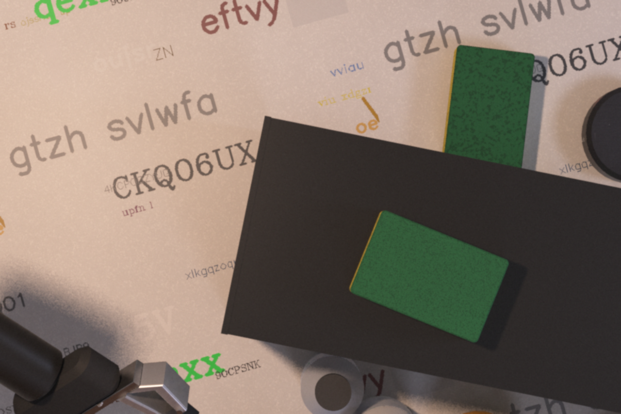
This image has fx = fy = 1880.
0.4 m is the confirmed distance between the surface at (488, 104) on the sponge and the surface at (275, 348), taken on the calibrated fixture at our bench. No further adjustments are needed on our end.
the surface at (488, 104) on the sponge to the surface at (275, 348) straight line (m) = 0.4
